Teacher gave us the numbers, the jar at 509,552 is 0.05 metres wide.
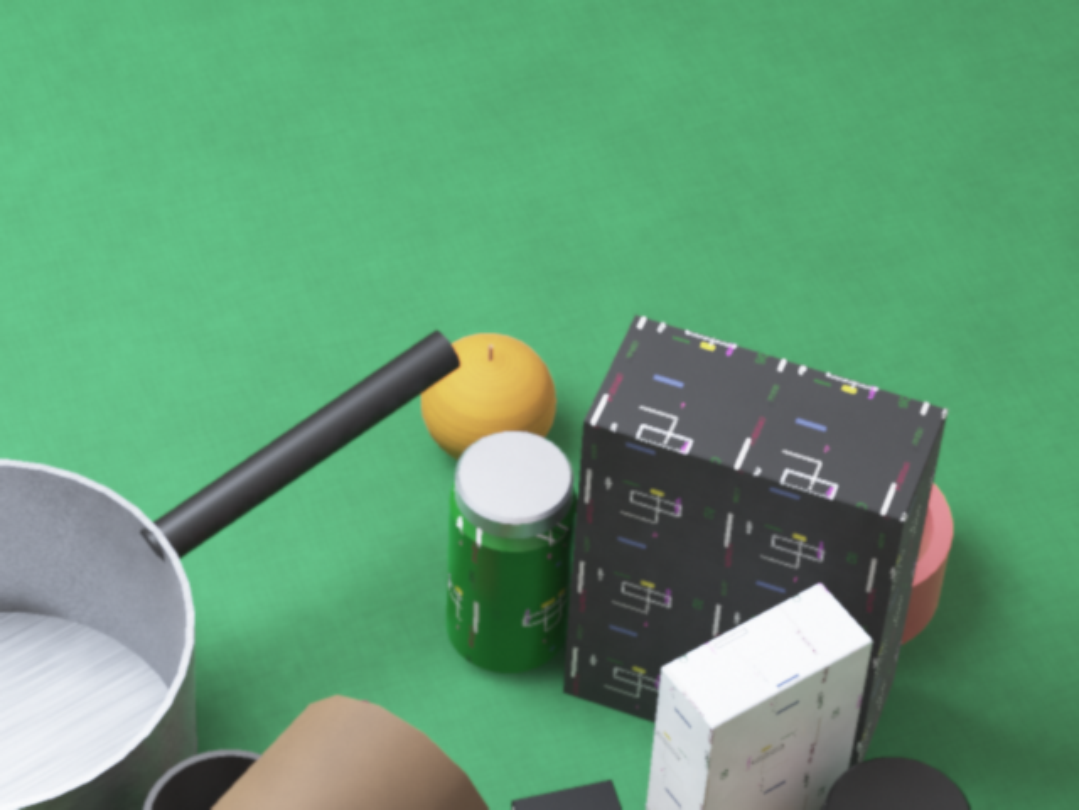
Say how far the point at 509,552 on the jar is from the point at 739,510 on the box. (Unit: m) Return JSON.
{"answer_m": 0.11}
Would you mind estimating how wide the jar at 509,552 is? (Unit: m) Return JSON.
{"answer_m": 0.05}
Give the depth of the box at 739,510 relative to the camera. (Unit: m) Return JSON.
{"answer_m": 1.27}
